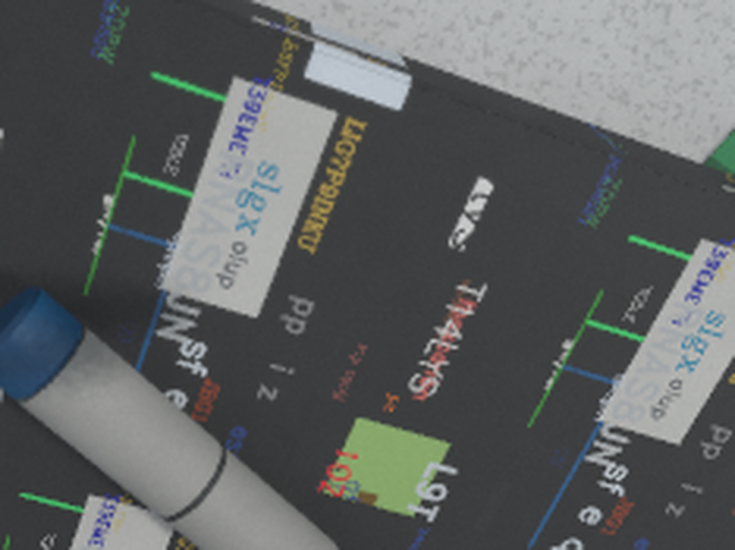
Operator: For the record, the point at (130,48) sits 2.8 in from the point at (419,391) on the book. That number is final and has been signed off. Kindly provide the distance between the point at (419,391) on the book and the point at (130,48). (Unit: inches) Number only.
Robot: 2.8
